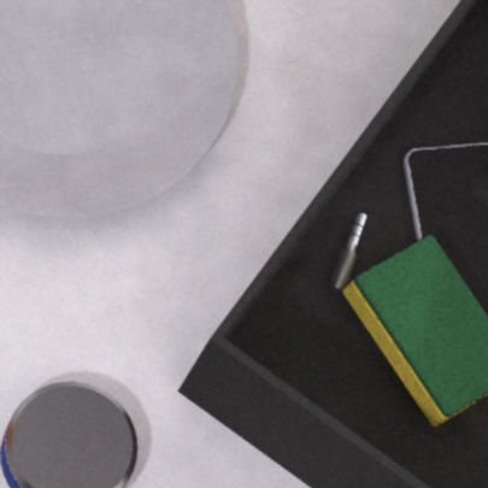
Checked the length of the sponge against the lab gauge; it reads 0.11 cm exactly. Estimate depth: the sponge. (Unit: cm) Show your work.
0.11 cm can't be right, so I'll go by the picture.
True size ≈ 11.1 cm
Edges: (386, 261), (479, 399)
Size in the image = √((479 - 386)² + (399 - 261)²) = 166 px
Focal length ≈ 3070 px
Distance from the camera = focal length · true size / size in the image = 3070 · 11.1 / 166 = 205.3 cm
